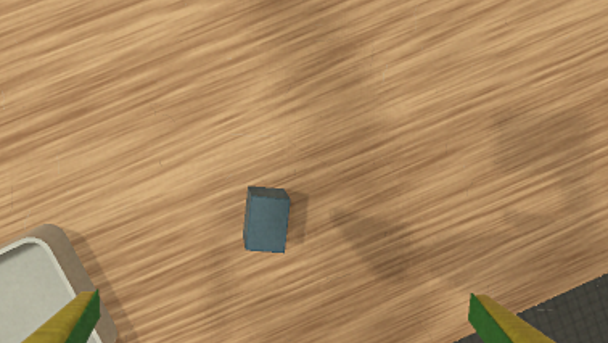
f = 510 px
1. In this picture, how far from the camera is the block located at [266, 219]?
12.8 inches
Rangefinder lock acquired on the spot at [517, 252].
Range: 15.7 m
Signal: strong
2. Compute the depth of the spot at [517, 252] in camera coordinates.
That 15.7 m doesn't fit this picture. I'd estimate 15.7 inches.
